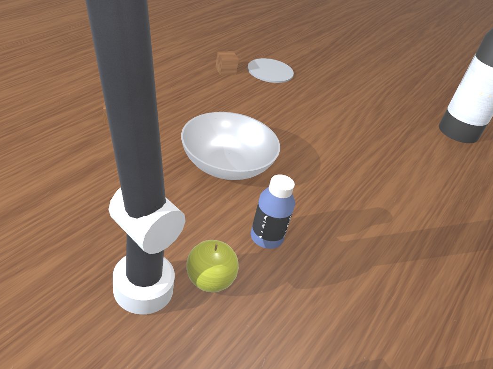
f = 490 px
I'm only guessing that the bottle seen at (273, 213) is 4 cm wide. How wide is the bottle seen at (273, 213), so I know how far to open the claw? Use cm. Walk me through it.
Depth ≈ 61.7 cm
Endpoints: (256, 206), (291, 216)
Size in the image = √((291 - 256)² + (216 - 206)²) = 36 px
True size = depth × size in the image / focal length = 61.7 × 36 / 490 = 4.5 cm
